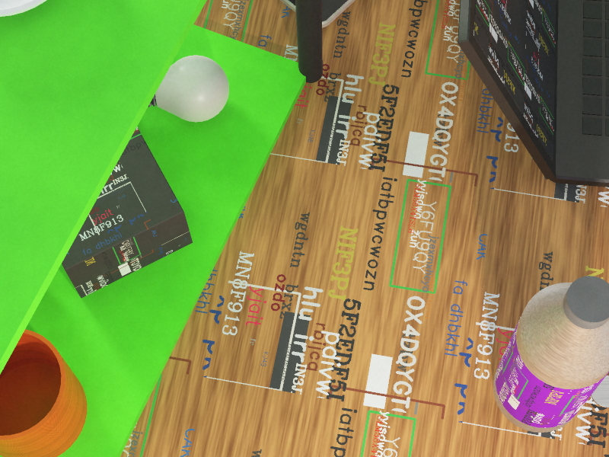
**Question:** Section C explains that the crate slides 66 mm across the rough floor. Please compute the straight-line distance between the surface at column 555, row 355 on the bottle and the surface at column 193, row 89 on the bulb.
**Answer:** 368 mm

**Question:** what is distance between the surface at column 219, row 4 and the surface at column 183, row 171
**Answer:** 172 mm

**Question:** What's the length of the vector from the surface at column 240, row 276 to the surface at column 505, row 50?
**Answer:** 272 mm

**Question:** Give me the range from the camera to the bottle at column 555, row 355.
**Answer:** 739 mm

